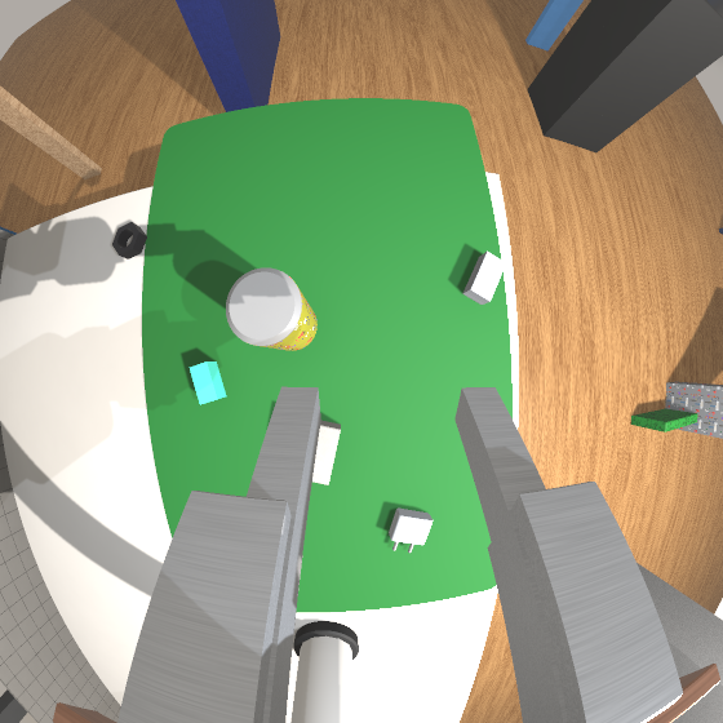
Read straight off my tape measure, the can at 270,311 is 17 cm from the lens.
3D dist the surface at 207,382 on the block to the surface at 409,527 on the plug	21.8 cm
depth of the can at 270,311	17 cm
